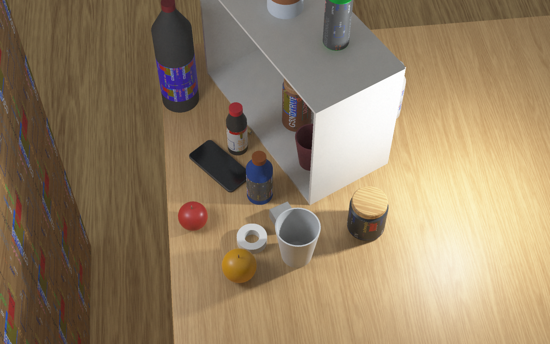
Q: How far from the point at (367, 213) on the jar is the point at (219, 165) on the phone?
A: about 38 cm
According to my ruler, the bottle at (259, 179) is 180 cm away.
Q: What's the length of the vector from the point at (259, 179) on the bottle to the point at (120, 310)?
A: about 117 cm
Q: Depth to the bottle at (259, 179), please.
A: 180 cm
